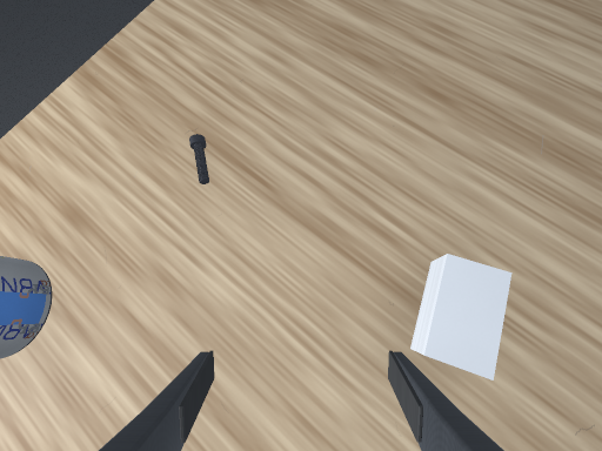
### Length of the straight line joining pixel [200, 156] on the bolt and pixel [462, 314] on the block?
Approximately 157mm.

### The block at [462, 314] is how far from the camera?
The block at [462, 314] sits about 122mm away.

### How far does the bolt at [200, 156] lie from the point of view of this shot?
The depth is 174mm.

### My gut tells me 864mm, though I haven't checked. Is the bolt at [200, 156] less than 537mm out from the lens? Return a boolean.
True

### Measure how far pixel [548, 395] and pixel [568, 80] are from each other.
~171mm

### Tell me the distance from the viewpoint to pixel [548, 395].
130mm.

